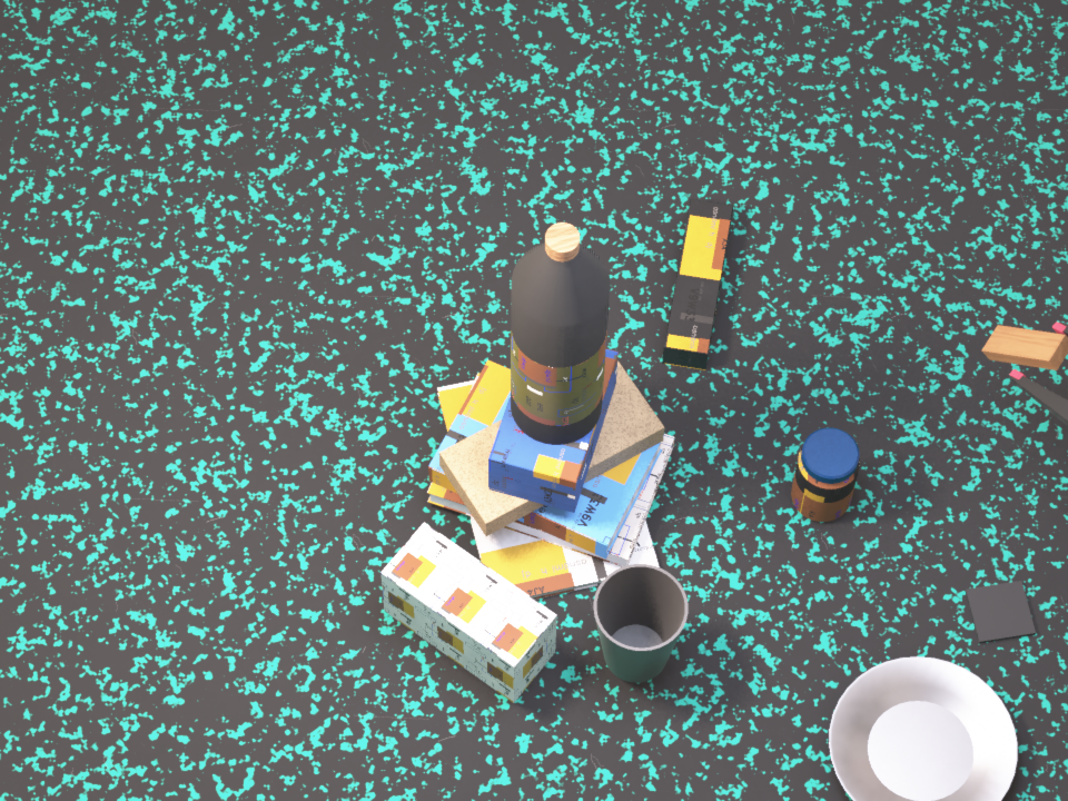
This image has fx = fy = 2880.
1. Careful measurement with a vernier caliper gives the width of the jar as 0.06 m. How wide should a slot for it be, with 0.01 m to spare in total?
0.07 m
